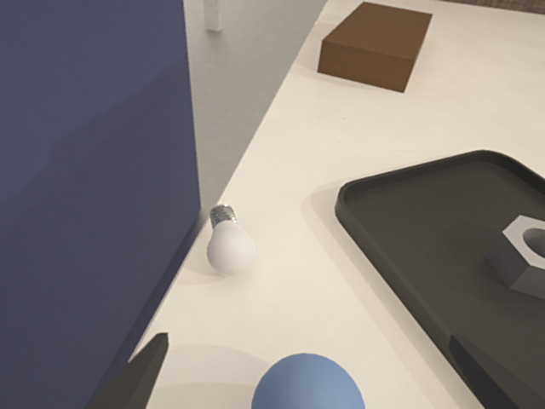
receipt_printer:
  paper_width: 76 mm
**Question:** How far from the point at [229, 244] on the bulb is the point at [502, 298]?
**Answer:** about 144 mm

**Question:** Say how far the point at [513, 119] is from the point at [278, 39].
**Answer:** about 2447 mm

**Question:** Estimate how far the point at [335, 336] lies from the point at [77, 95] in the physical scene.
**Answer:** about 554 mm

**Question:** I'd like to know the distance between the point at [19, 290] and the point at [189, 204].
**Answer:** about 620 mm

